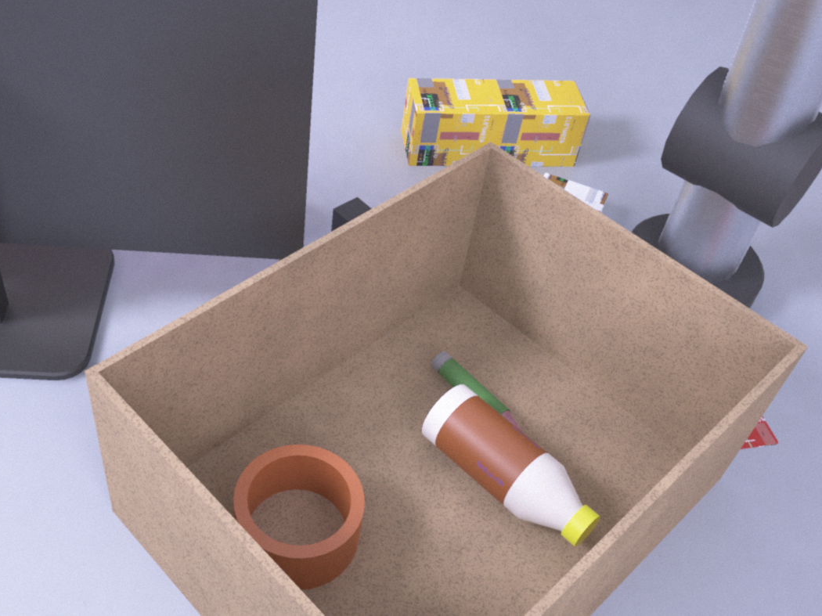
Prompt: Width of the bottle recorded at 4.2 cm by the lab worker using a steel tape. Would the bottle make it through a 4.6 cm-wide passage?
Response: Yes

